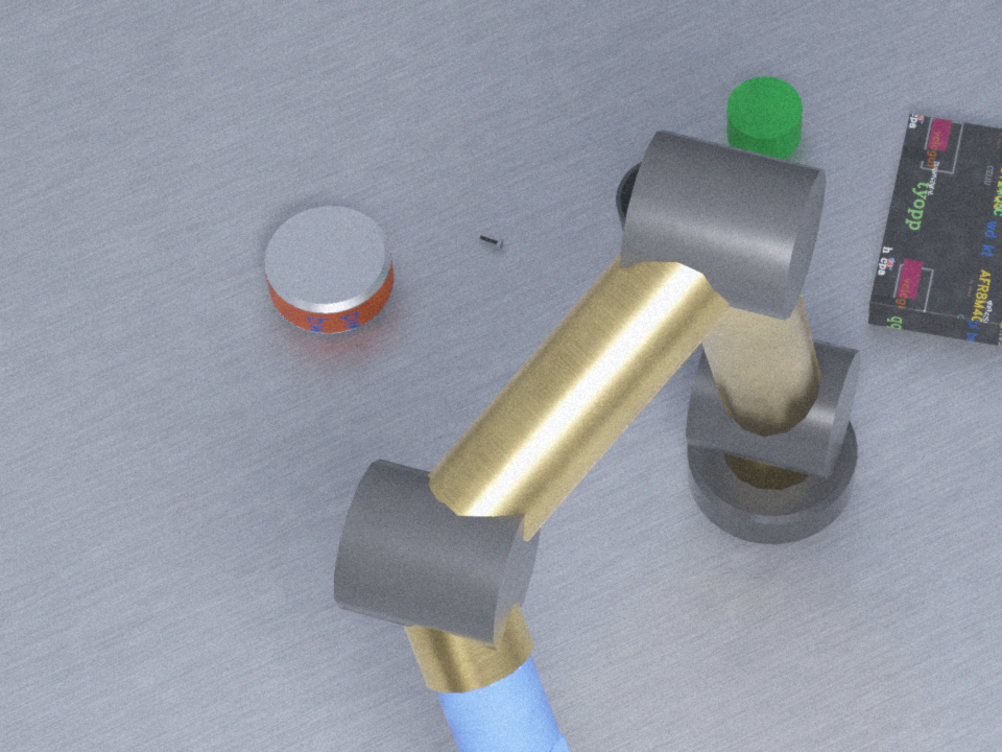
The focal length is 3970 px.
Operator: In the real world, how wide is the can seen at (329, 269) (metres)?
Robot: Something like 0.08 m.
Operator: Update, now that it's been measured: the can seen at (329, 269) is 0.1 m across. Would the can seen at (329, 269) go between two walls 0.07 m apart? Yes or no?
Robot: no
